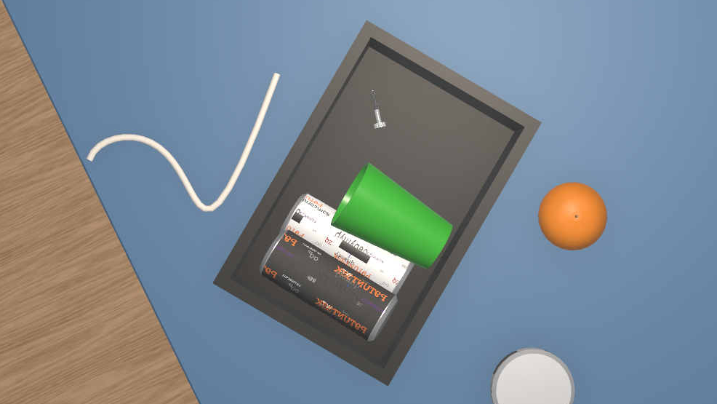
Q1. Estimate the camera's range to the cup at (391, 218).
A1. About 2 m.

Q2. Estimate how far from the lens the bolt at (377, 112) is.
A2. About 2.11 m.

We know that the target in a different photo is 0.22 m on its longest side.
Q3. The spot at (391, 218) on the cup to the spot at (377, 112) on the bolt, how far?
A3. About 0.16 m.

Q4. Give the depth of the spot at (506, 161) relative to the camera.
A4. About 2.01 m.

